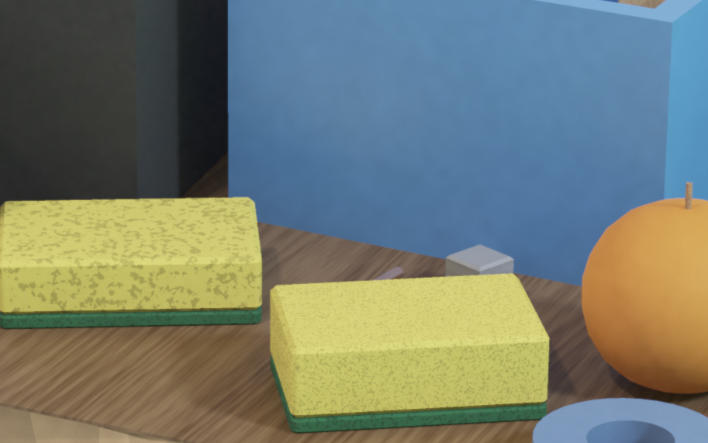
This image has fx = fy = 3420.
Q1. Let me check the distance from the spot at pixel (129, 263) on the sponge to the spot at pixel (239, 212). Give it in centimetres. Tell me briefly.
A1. ~7 cm

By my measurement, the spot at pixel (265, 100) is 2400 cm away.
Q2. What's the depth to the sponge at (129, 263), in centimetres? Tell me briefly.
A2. Around 136 cm.

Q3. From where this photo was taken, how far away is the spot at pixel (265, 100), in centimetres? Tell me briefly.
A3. That 2400 cm doesn't fit this picture. I'd estimate 145 cm.

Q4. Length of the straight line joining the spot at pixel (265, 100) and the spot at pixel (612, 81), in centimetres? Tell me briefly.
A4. 16 cm or so.

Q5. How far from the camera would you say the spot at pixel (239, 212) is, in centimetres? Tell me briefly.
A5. I'd estimate 141 cm.

